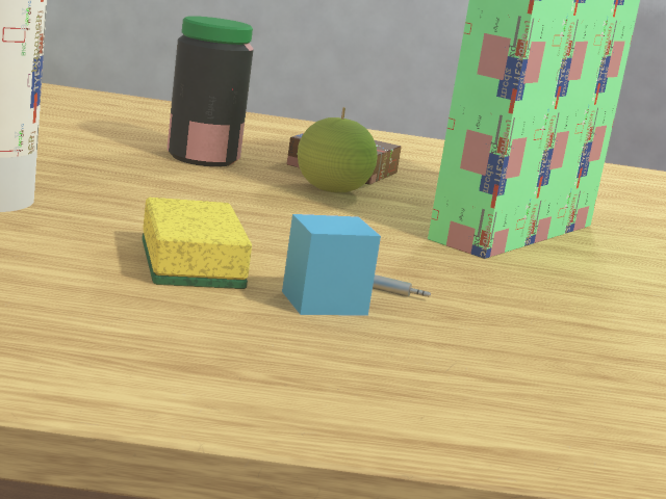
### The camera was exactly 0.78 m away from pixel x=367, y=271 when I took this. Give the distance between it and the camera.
0.78 m

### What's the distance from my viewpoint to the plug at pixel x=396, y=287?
about 0.839 m

